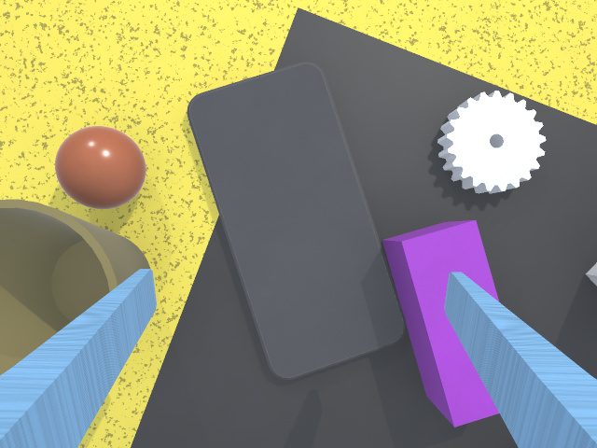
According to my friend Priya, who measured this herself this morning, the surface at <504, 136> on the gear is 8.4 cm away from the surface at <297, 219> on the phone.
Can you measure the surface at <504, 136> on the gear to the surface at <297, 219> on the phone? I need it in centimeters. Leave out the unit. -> 8.4
